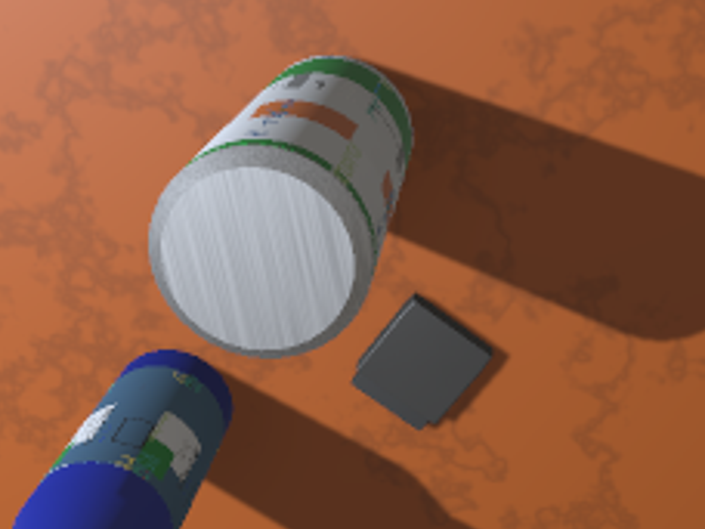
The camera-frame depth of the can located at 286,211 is 258 millimetres.
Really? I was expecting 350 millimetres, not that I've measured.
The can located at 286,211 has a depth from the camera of 258 millimetres.
